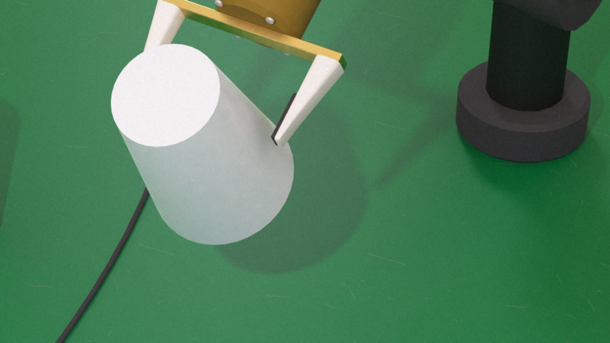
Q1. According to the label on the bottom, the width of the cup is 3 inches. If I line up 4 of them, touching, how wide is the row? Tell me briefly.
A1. That would be 12 inches.

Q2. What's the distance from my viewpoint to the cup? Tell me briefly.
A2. Measured from the camera, the cup is 35 inches away.

